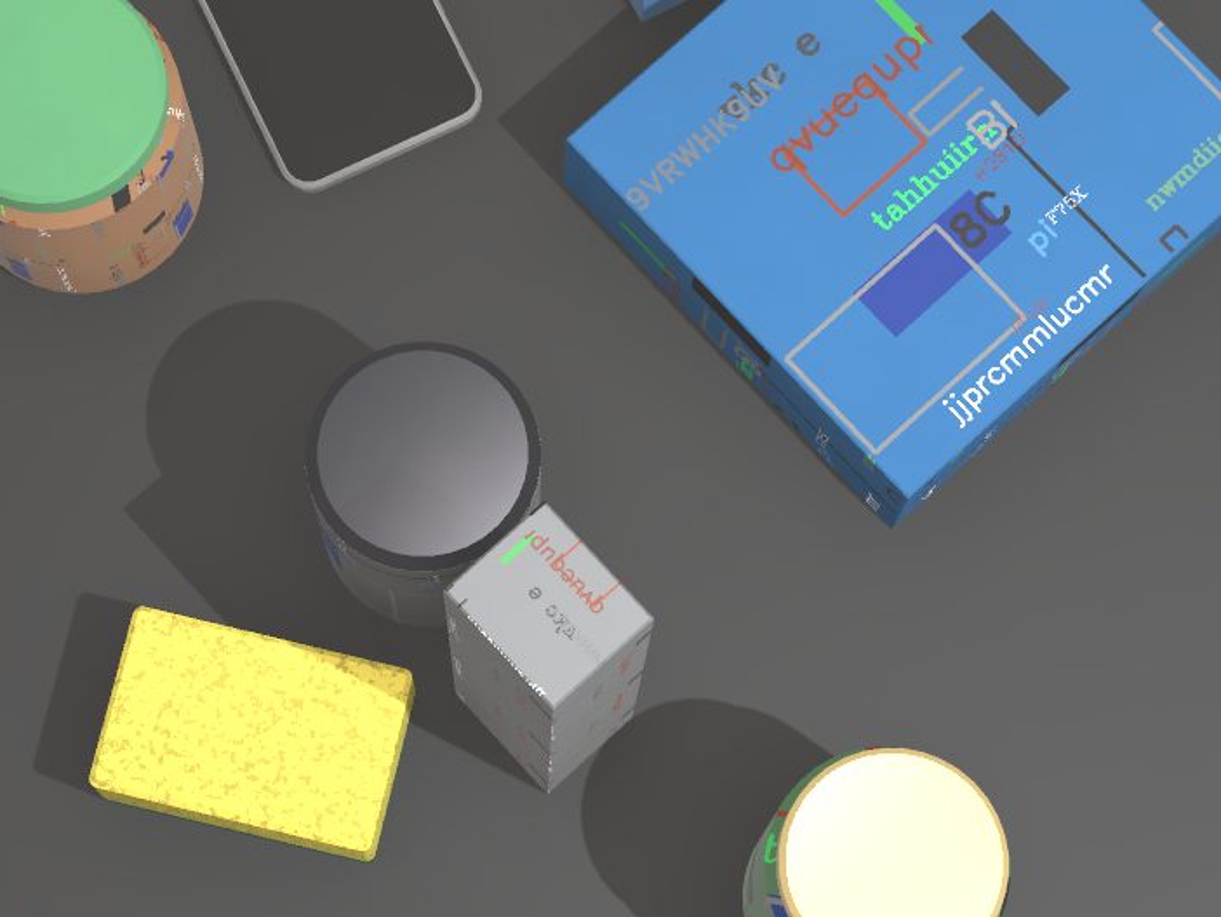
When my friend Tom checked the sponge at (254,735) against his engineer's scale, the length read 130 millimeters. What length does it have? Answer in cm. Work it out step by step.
Actual size = 13.0 cm (as stated)
So the length is 13.0 cm.
